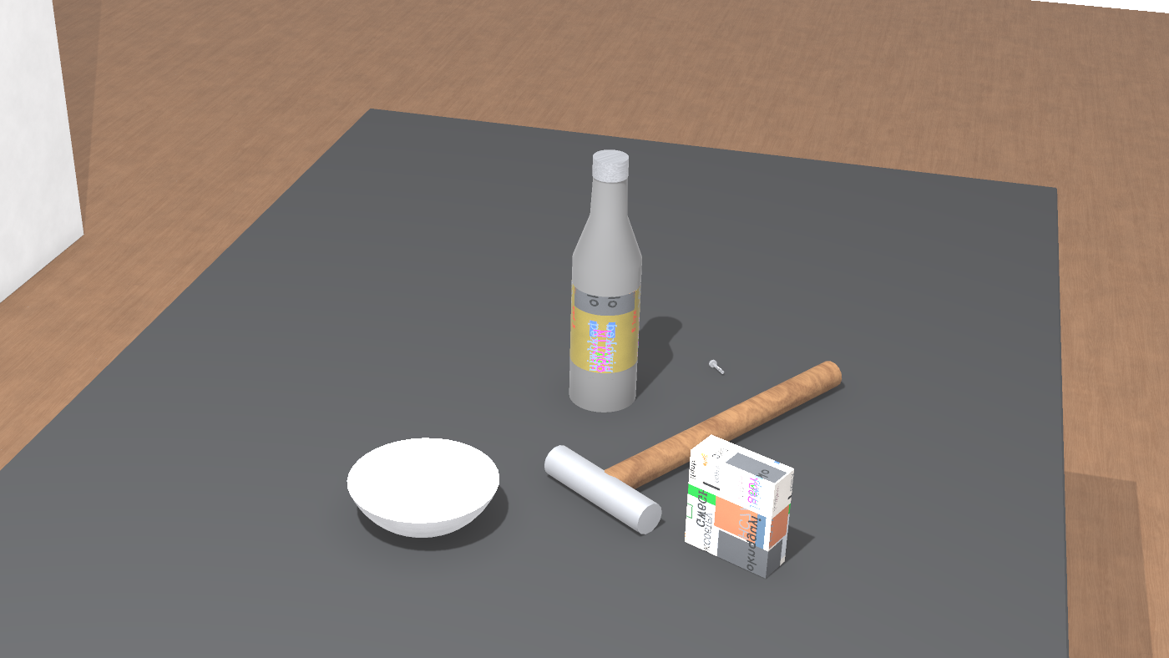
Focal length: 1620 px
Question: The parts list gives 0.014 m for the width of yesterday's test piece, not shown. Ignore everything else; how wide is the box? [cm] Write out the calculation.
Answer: Depth ≈ 123.0 cm
Edges: (687, 501), (789, 512)
Size in pixels = √((789 - 687)² + (512 - 501)²) = 103 px
Actual size = depth · size in pixels / focal length = 123.0 · 103 / 1620 = 7.8 cm
